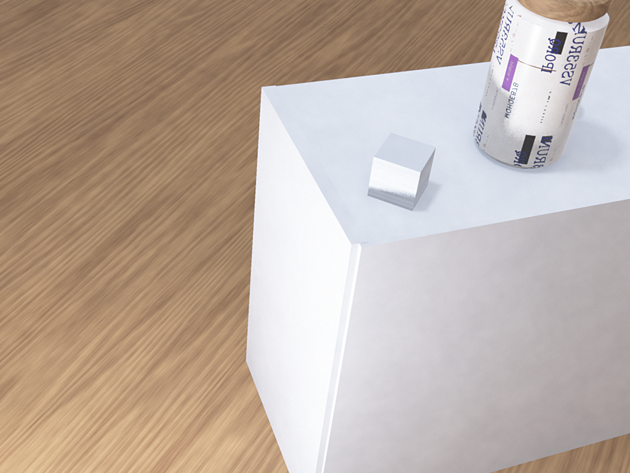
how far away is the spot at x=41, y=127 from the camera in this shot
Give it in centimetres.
122.6 cm
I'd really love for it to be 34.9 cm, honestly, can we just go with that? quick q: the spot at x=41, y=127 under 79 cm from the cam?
No
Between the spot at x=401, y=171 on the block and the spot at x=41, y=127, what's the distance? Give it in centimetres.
77.7 cm
